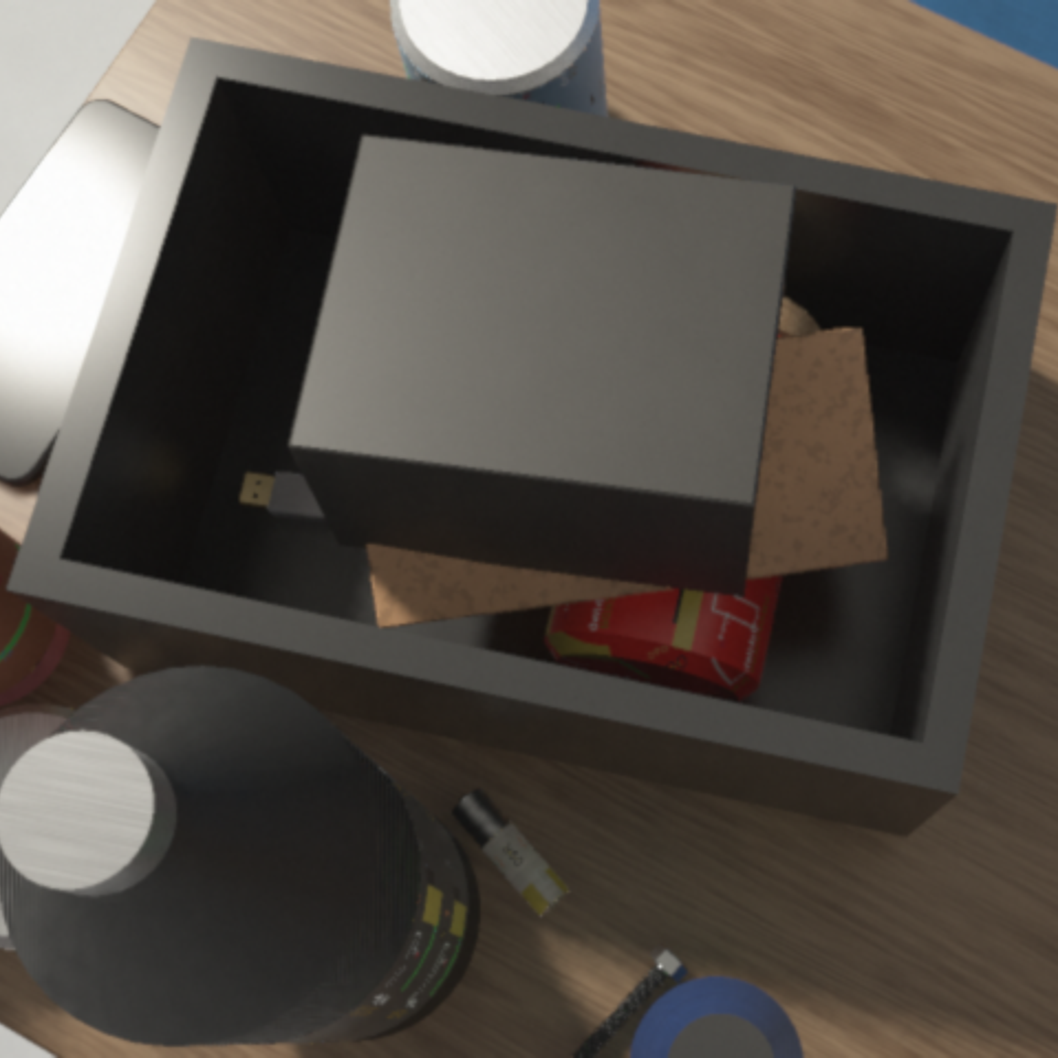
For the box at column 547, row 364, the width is 0.135 m.
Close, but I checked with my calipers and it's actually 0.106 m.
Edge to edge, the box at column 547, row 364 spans 0.106 m.
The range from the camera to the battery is 0.487 m.
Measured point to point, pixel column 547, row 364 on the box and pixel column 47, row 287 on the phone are 0.221 m apart.
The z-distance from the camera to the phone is 0.54 m.
